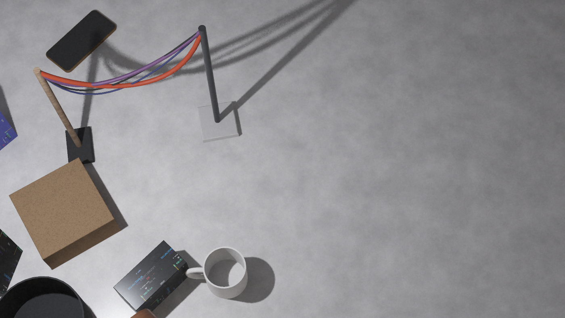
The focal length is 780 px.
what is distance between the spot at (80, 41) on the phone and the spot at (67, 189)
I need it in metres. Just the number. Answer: 0.39
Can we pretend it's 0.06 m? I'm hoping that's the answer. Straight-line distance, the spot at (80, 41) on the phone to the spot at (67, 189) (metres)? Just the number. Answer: 0.39
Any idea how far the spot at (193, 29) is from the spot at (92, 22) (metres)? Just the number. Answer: 0.23
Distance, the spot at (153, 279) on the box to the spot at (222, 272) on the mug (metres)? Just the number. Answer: 0.15
